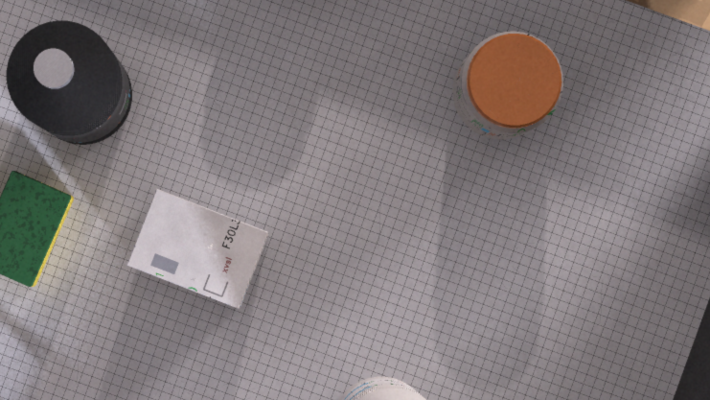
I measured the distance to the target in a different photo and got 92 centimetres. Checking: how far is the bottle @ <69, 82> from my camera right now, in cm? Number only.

200

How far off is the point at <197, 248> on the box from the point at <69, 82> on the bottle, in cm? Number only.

20

